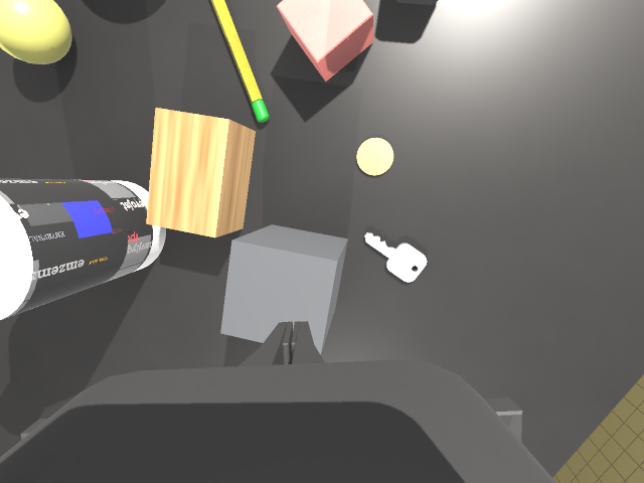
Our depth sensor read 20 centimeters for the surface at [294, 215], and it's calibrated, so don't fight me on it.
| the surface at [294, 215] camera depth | 20 centimeters |
